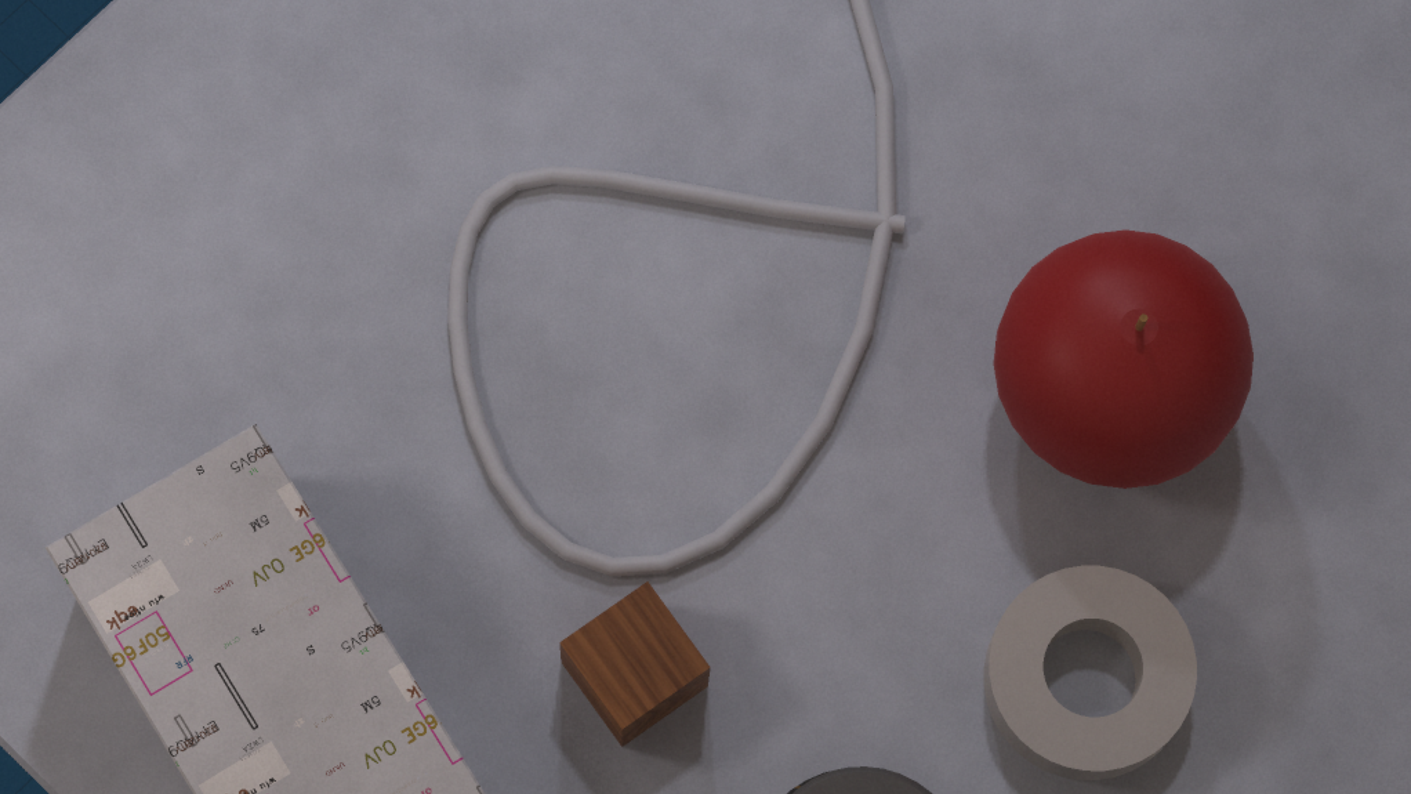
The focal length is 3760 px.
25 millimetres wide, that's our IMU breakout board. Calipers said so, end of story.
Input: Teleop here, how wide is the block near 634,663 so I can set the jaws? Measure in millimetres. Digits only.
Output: 36
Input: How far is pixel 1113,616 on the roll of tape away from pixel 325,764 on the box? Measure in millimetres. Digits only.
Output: 256
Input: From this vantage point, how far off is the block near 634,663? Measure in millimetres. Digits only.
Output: 1171
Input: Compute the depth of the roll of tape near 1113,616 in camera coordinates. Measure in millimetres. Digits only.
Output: 1197
